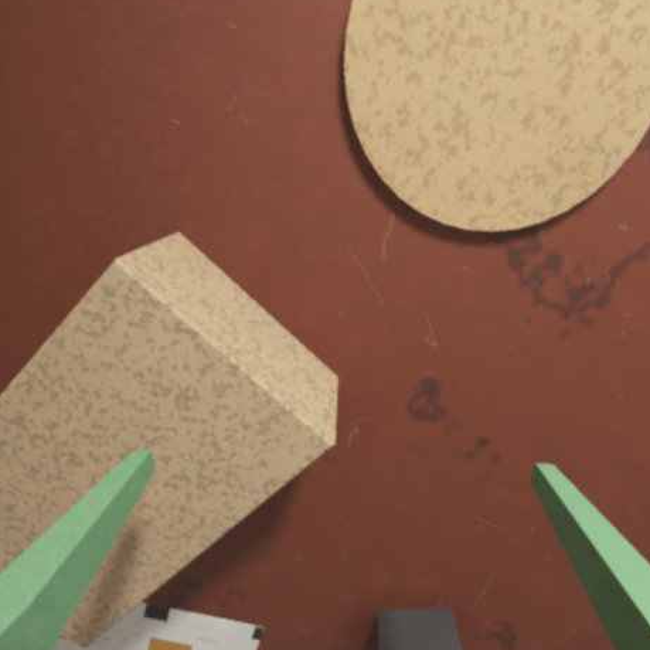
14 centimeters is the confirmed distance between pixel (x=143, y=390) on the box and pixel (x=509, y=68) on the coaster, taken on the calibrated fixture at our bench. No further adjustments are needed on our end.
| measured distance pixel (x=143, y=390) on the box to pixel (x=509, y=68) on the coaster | 14 centimeters |
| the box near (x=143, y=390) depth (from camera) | 12.3 centimeters |
